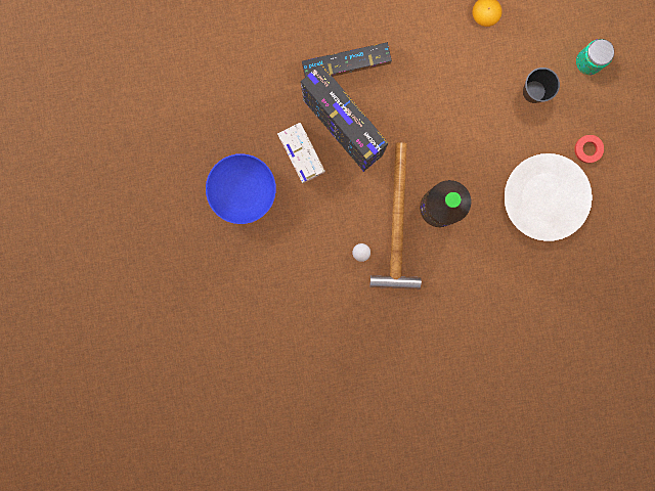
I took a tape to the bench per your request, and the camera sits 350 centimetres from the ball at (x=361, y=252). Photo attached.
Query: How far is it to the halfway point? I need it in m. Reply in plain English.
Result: That would be 1.75 m.
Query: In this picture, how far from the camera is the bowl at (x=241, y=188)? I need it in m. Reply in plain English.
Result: The distance from the camera to the bowl at (x=241, y=188) is 3.55 m.
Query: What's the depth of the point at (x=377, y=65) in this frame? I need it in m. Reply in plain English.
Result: Relative to the camera, the point at (x=377, y=65) sits at a depth of 3.54 m.
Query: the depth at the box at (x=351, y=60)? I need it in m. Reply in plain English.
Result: The range from the camera to the box at (x=351, y=60) is 3.51 m.
